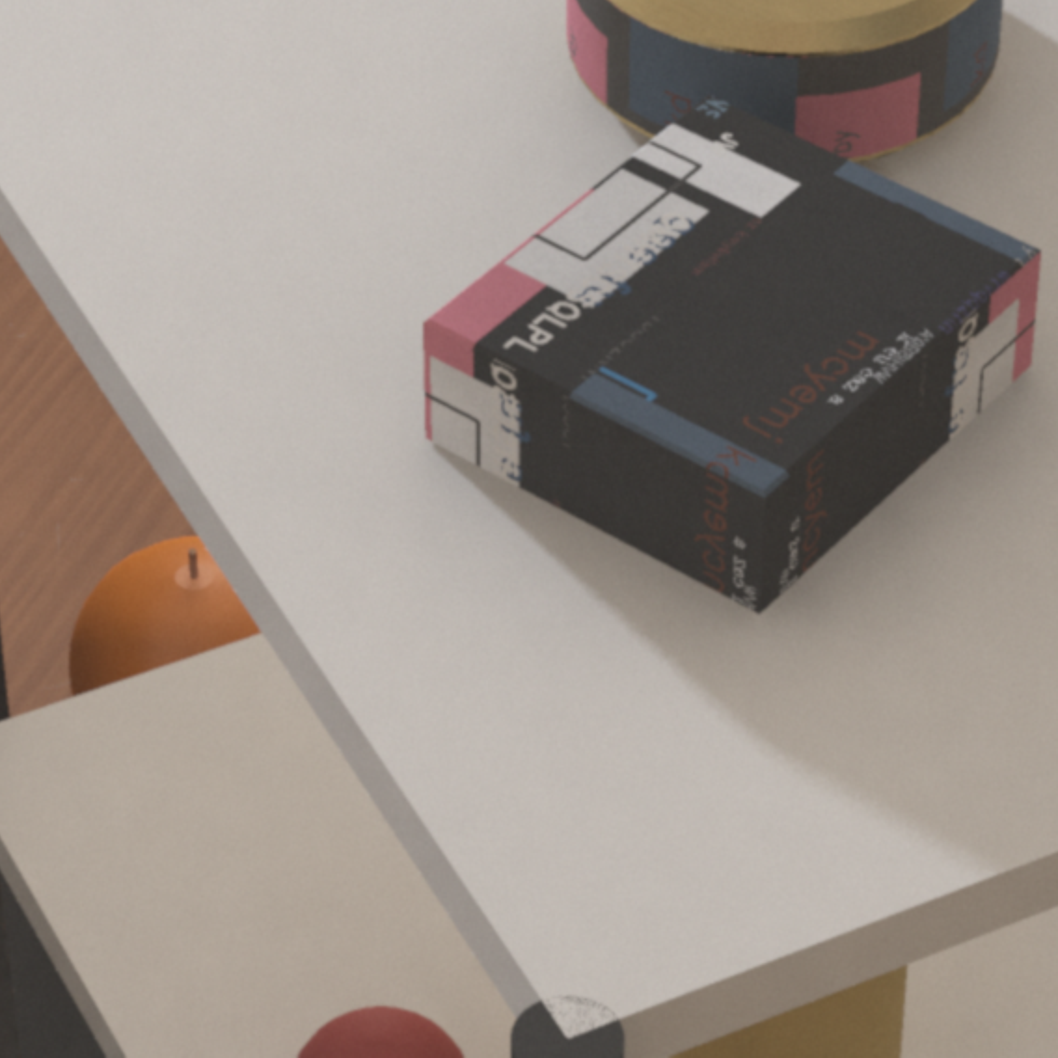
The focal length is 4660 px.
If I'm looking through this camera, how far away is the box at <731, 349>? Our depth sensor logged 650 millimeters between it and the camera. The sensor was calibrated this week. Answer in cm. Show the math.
Depth ≈ 65.0 cm (your figure)
No estimate is needed, so the answer is 65.0 cm.
